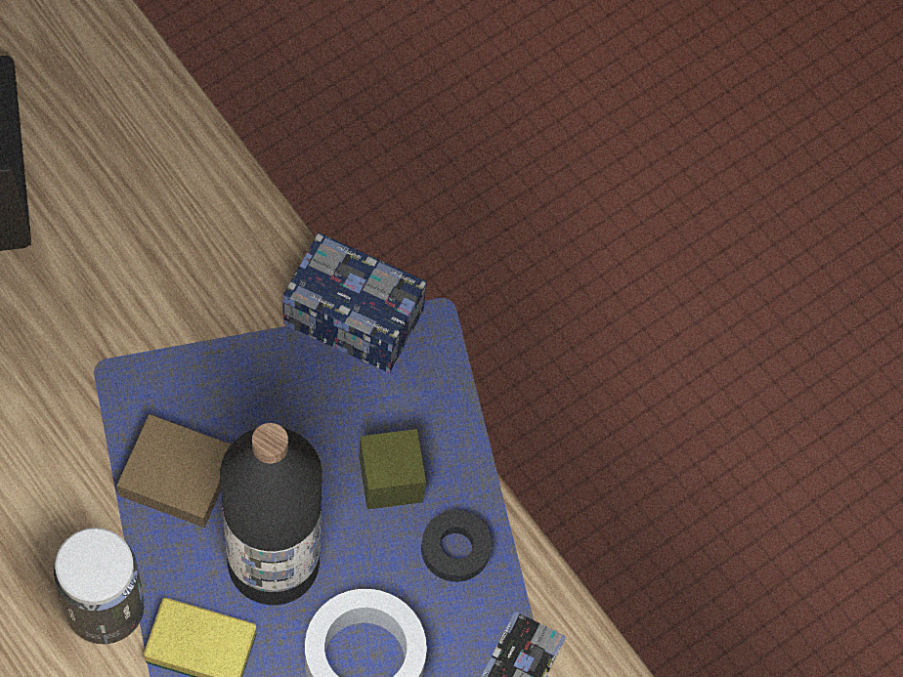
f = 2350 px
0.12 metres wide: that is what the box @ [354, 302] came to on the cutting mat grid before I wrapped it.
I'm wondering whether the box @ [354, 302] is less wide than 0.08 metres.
no
